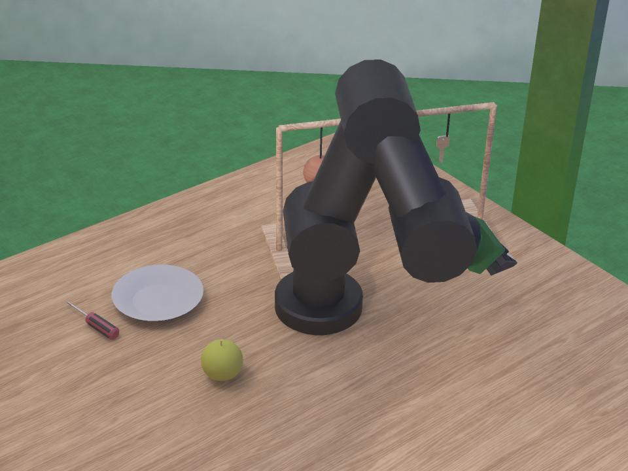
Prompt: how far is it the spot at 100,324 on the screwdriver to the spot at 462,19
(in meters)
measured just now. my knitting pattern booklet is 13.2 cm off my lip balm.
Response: 2.81

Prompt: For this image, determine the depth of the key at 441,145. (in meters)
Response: 1.91

